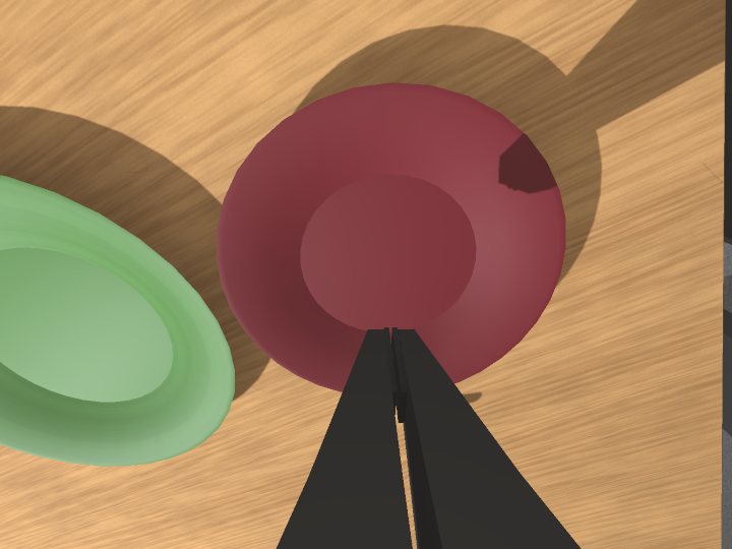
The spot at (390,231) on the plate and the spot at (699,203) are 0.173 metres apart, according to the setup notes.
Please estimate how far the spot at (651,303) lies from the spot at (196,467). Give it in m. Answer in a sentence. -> The Euclidean distance from the spot at (651,303) to the spot at (196,467) measures 0.384 metres.
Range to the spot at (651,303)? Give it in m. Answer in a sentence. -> The scene depth at the spot at (651,303) is 0.215 metres.
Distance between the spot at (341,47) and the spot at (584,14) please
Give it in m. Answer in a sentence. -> Measured point to point, the spot at (341,47) and the spot at (584,14) are 0.106 metres apart.
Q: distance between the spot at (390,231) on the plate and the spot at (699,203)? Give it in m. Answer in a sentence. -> A string stretched from the spot at (390,231) on the plate to the spot at (699,203) would measure 0.173 metres.
